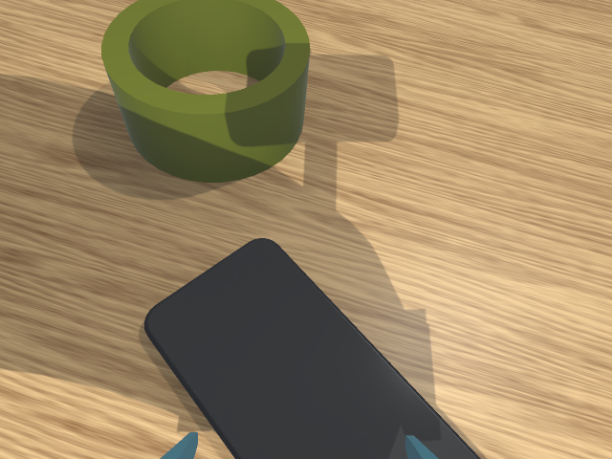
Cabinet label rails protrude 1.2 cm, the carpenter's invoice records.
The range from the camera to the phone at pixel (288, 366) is 18.4 cm.
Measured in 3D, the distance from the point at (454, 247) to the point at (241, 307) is 11 cm.
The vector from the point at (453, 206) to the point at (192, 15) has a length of 17.6 cm.
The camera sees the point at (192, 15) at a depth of 25.4 cm.
